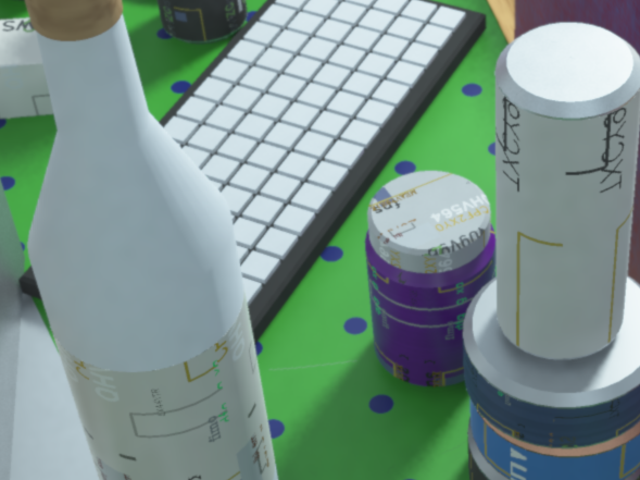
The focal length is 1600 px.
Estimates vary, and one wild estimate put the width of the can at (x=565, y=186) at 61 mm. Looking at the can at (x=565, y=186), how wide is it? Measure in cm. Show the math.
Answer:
Distance ≈ 59.9 cm
Edges: (496, 191), (634, 191)
Size in pixels = 634 - 496 = 138 px
Actual size = distance · size in pixels / focal length = 59.9 · 138 / 1600 = 5.2 cm
